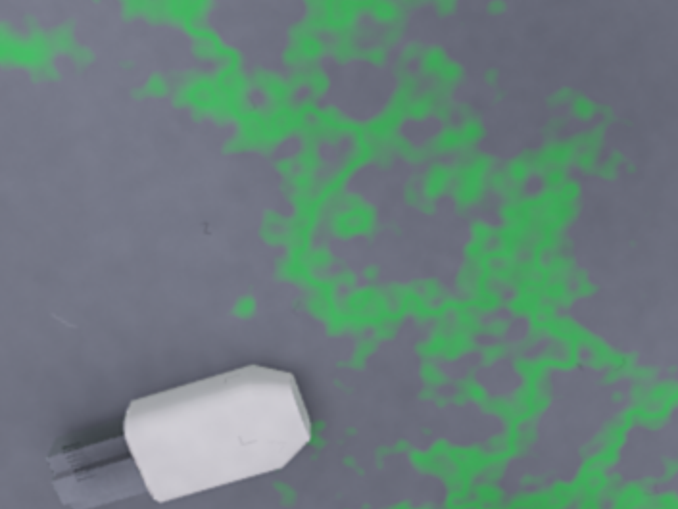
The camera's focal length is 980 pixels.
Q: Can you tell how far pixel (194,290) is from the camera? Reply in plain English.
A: Its depth is about 163mm.
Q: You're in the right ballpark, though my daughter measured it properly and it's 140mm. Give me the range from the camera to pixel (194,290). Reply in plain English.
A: It's 140mm away.
